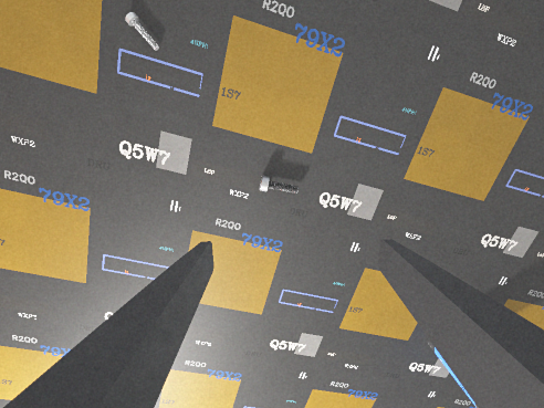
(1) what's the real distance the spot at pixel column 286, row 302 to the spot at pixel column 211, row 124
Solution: 21.5 cm.
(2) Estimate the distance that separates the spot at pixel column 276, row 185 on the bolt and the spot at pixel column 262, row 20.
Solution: 13.9 cm.
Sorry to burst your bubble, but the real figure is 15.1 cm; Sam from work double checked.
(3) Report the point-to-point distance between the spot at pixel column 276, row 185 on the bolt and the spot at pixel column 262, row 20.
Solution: 15.1 cm.
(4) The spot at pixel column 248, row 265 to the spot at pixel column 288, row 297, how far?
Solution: 7 cm.
